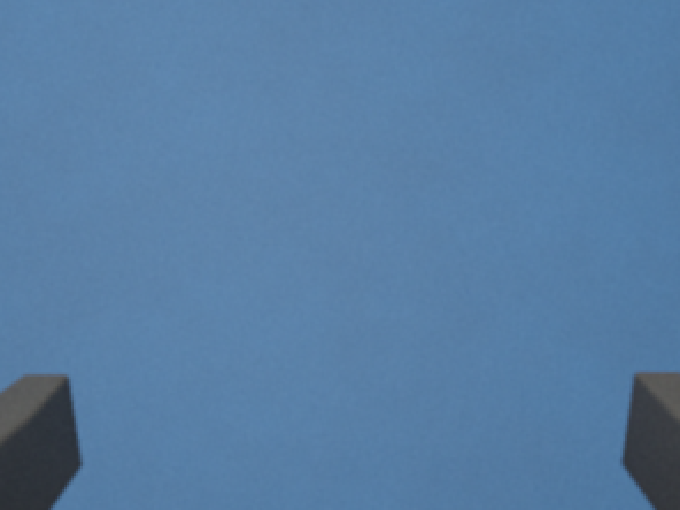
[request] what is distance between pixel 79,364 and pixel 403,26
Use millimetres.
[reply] About 200 mm.
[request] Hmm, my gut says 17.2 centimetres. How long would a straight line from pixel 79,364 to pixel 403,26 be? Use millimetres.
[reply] 200 mm
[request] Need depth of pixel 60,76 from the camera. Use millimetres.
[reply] Its depth is about 301 mm.
